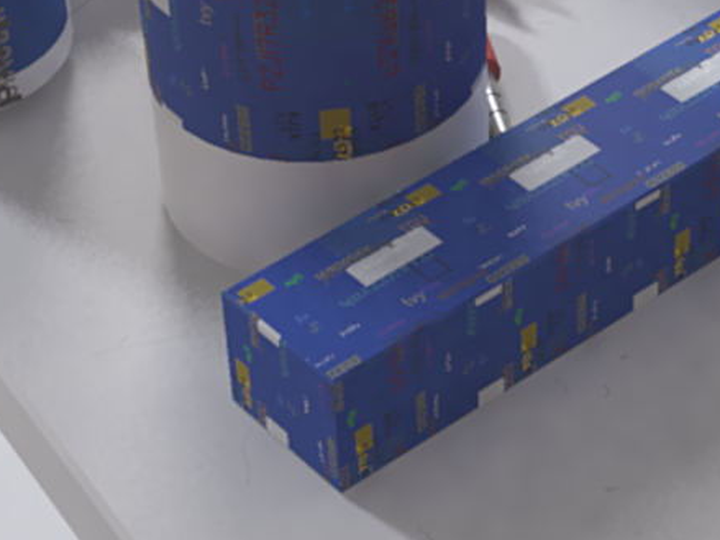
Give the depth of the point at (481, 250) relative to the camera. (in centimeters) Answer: 66.2
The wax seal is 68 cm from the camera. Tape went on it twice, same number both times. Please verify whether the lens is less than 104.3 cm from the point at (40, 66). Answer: yes
